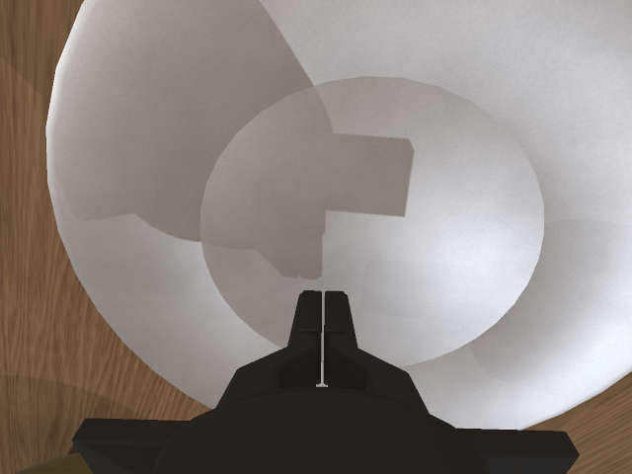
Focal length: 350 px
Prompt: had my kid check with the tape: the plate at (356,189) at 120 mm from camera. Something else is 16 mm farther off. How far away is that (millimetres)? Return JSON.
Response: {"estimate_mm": 136}

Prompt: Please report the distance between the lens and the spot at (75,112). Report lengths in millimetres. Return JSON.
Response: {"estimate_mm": 104}

